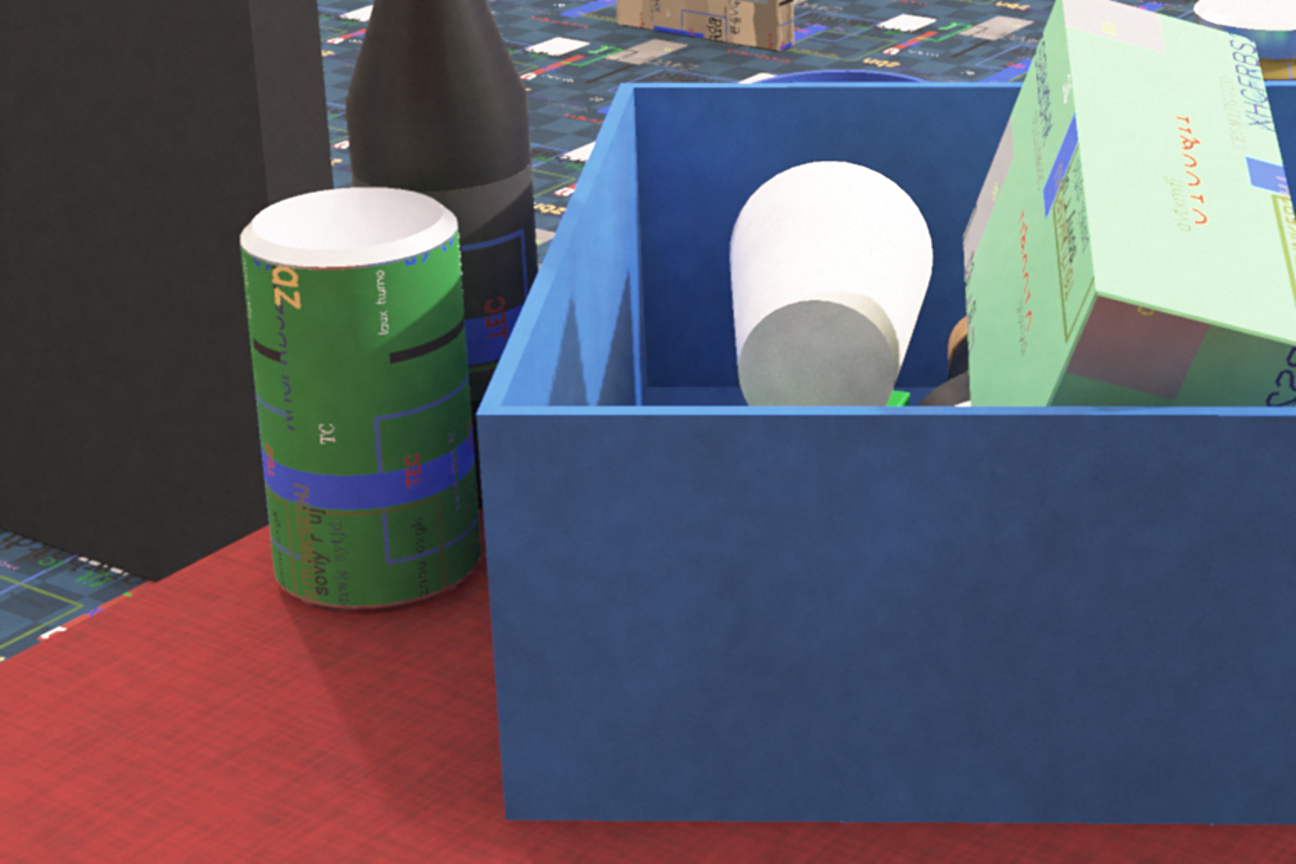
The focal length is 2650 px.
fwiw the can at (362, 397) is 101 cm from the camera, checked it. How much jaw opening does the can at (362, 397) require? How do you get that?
Depth: about 101.0 cm (your figure)
Opposite edges: (258, 411), (468, 390)
Apparent size = sqrt((468 - 258)^2 + (411 - 390)^2) = 211 px
Real size = depth * apparent size / focal length = 101.0 * 211 / 2650 = 8.0 cm
